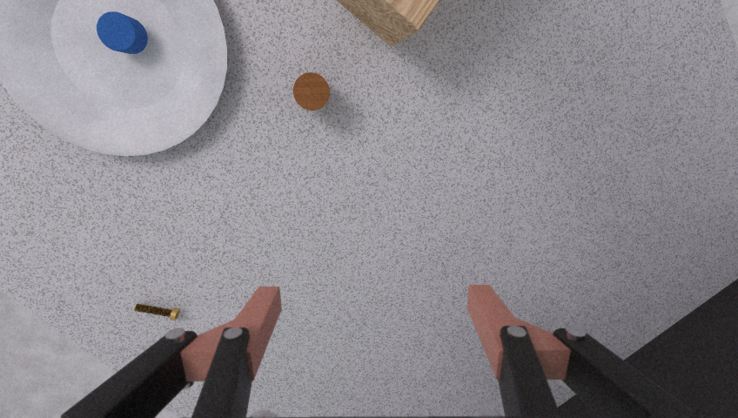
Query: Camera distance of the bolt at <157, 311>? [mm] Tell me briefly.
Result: 374 millimetres, roughly.
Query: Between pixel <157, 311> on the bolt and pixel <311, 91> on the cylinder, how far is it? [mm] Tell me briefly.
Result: ~264 millimetres
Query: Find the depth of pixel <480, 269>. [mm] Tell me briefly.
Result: Estimated at 422 millimetres.
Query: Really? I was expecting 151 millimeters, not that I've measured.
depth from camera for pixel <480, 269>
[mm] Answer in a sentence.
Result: It's 422 millimetres away.
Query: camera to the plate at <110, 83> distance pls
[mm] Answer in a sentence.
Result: I'd say 315 millimetres.
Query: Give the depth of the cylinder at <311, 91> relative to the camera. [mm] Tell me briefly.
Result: Around 299 millimetres.
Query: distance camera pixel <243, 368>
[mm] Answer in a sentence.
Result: It's about 90 millimetres away.
